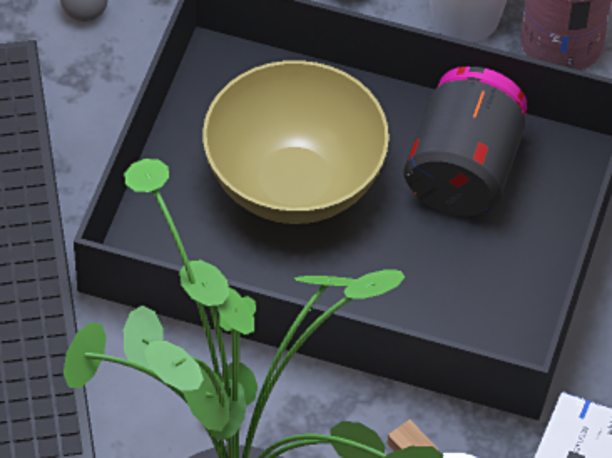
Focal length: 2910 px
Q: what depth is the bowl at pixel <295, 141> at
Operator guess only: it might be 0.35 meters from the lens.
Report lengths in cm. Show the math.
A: Actual size ≈ 15.4 cm
Endpoints: (204, 142), (387, 142)
Apparent size = 387 − 204 = 183 px
Depth = focal length × actual size / apparent size = 2910 × 15.4 / 183 = 244.9 cm
